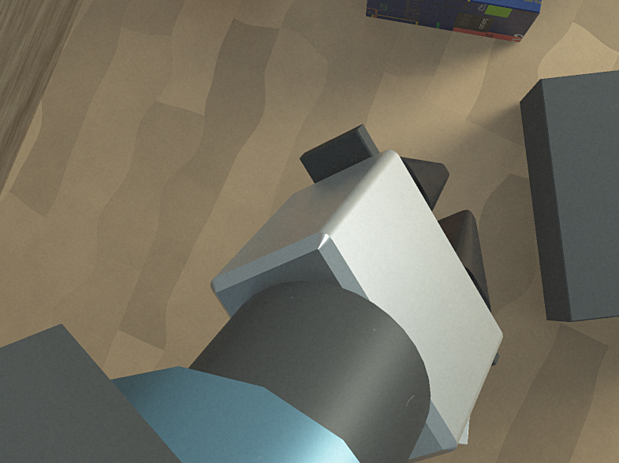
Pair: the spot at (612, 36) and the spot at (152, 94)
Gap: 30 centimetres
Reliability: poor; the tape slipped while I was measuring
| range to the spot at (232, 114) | 72.6 centimetres |
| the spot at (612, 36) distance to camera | 72.2 centimetres |
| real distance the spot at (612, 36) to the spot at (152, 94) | 31.7 centimetres |
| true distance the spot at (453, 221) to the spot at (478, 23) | 35.9 centimetres |
